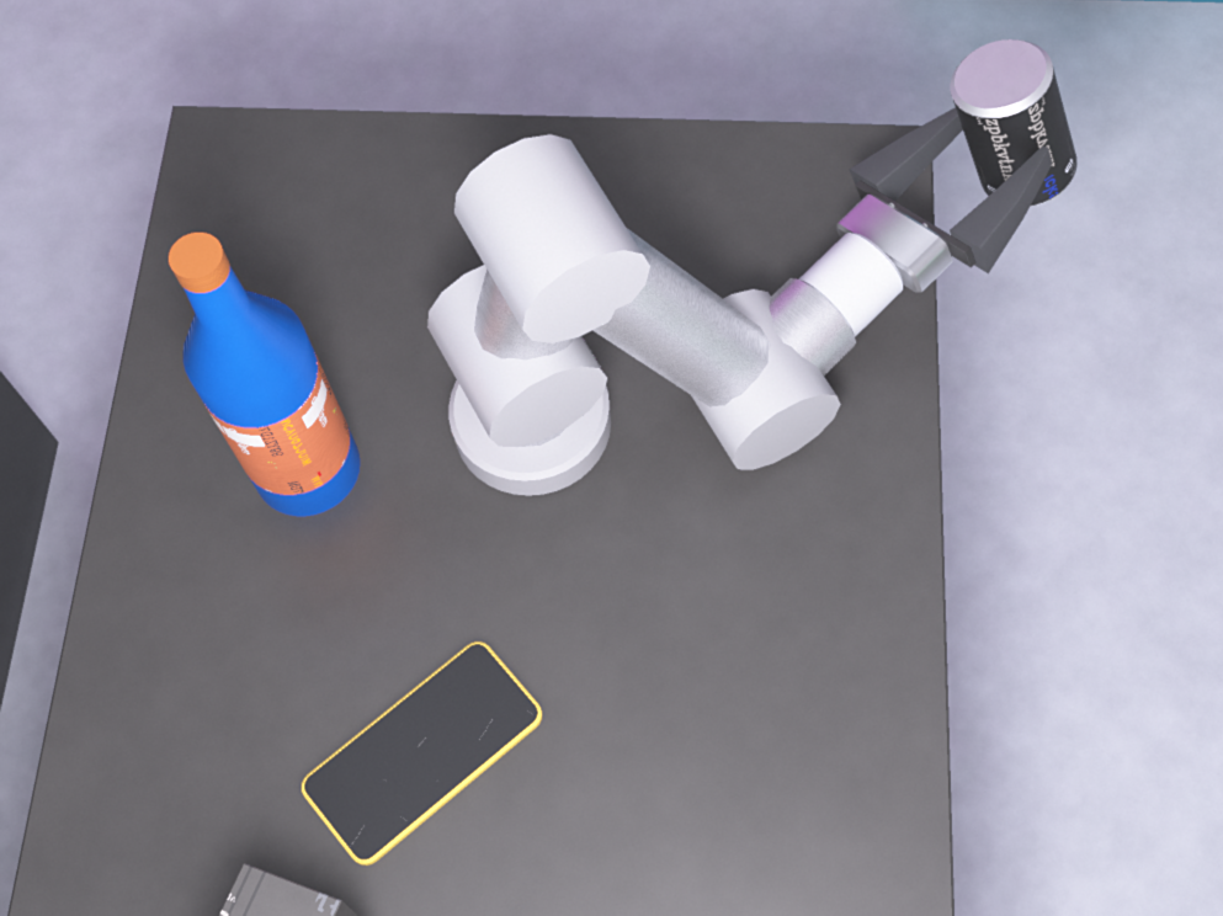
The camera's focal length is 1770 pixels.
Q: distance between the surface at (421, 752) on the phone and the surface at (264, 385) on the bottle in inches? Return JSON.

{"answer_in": 10.6}

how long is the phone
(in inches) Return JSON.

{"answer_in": 6}

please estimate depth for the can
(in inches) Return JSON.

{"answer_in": 48.7}

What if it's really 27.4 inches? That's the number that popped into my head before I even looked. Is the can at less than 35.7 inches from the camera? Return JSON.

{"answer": false}

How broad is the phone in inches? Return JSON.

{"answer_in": 2.8}

